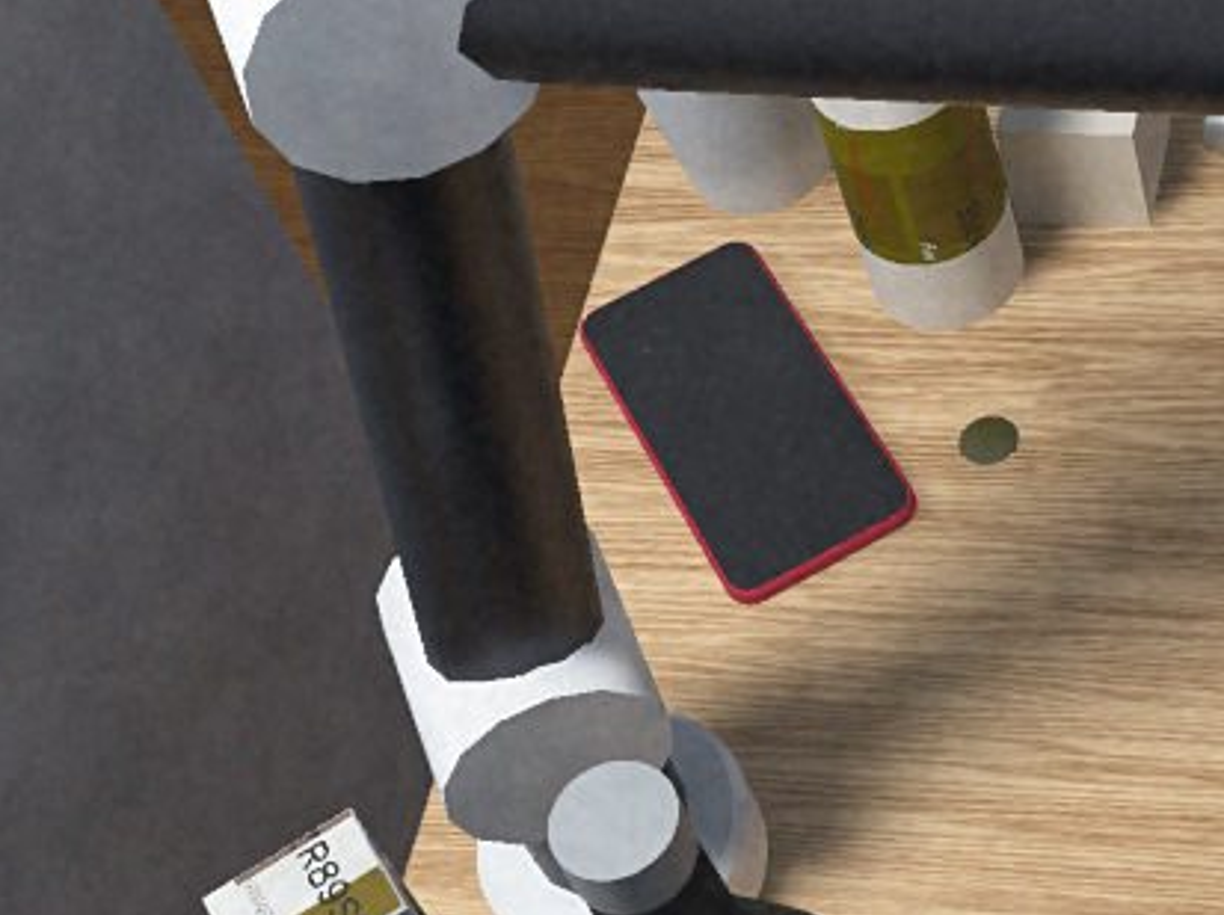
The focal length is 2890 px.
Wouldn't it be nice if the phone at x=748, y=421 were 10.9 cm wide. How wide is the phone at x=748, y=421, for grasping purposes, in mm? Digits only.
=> 75
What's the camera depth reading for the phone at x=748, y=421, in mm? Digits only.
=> 1082
